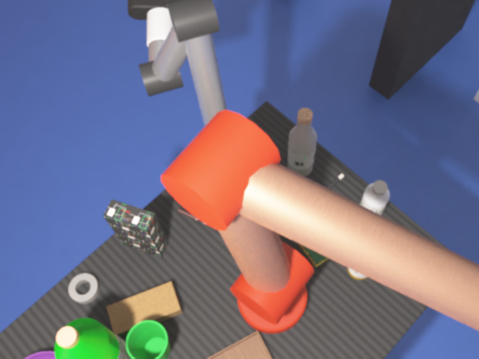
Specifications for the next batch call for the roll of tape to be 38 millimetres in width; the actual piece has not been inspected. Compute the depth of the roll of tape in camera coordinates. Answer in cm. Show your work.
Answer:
Real size ≈ 5.9 cm
Edge pixels: (73, 299), (94, 278)
Size in pixels = sqrt((94 - 73)^2 + (299 - 278)^2) = 30 px
Focal length ≈ 570 px
Depth = focal length * real size / size in pixels = 570 * 5.9 / 30 = 112.1 cm
